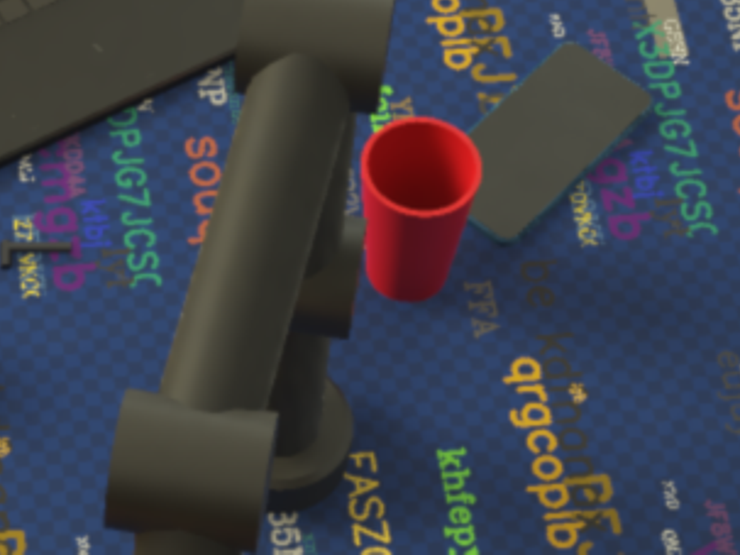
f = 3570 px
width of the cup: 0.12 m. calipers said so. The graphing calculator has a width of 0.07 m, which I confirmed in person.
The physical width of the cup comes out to 0.12 m.
